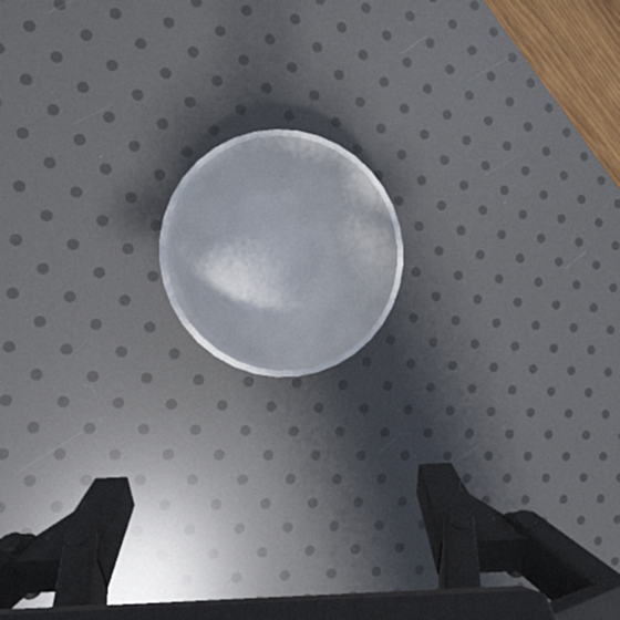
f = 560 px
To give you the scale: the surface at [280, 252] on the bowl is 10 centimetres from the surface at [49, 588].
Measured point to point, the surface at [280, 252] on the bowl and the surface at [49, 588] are 10 centimetres apart.
